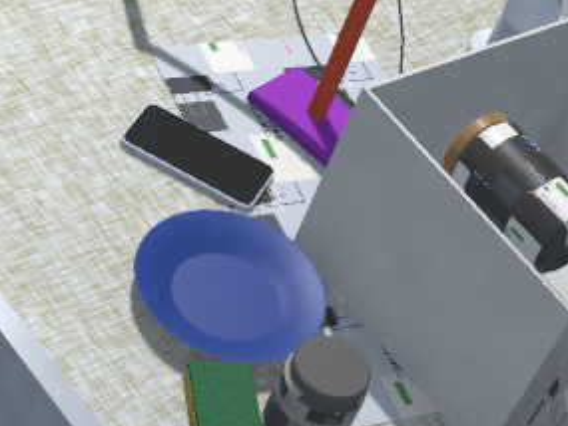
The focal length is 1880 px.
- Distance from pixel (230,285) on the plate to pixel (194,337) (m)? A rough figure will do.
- 0.1m
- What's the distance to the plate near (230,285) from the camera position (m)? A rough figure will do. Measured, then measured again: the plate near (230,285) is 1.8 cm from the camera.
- I think there's been a mix-up: it looks like 1.8m, not 1.8 cm.
